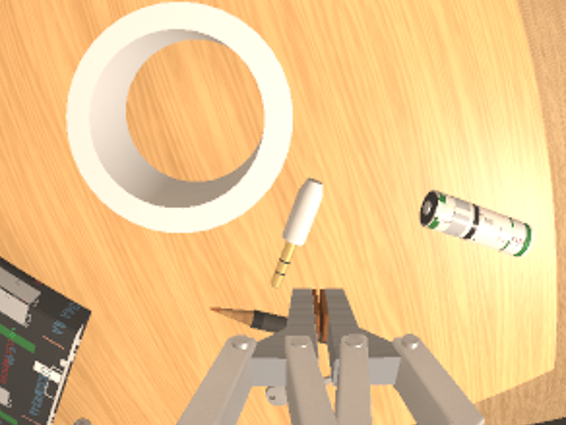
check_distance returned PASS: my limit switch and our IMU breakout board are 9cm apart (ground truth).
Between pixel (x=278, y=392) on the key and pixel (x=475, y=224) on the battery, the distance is 17cm.
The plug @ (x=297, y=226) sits 22cm from the camera.
